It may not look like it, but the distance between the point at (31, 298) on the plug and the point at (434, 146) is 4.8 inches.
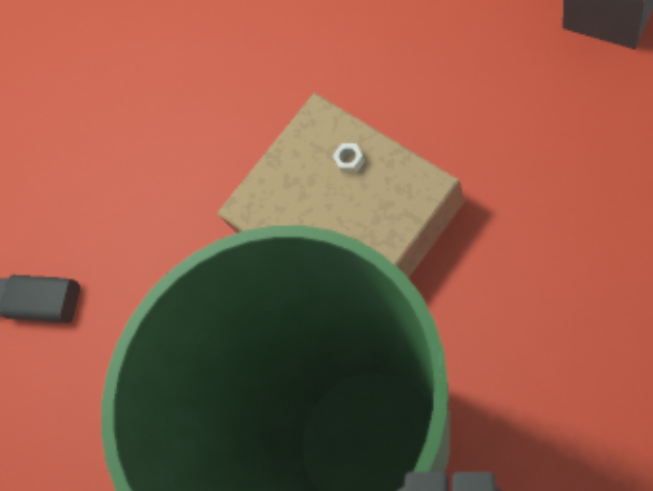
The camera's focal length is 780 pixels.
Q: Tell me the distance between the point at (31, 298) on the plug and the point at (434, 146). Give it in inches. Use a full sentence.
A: Measured point to point, the point at (31, 298) on the plug and the point at (434, 146) are 4.8 inches apart.
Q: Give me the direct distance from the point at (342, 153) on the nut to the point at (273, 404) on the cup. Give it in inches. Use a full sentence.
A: Measured point to point, the point at (342, 153) on the nut and the point at (273, 404) on the cup are 2.7 inches apart.
